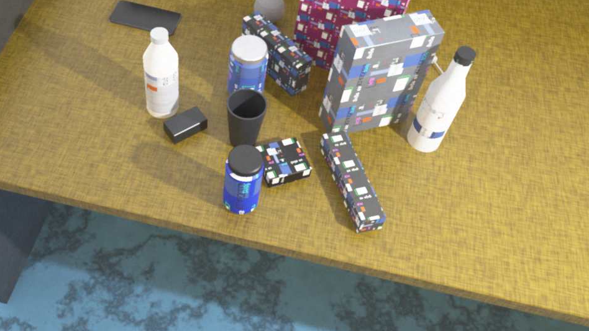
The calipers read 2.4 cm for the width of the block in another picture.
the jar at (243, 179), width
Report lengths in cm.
Somewhere near 5.8 cm.

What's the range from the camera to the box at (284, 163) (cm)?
It's about 110.7 cm away.

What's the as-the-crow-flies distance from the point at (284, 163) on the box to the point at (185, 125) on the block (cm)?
That's roughly 19.5 cm.

